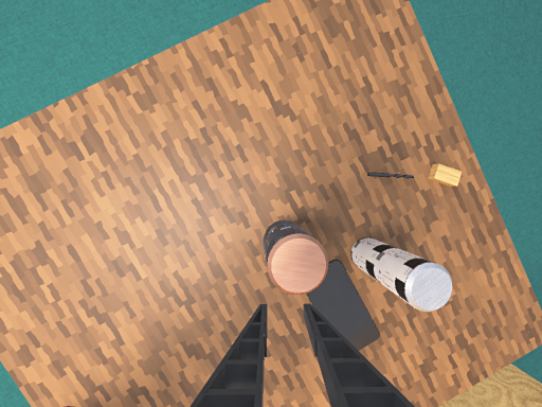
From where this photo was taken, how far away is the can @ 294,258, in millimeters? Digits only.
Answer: 218
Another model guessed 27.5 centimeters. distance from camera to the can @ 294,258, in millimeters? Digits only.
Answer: 218
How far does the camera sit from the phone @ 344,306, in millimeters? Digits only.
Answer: 345
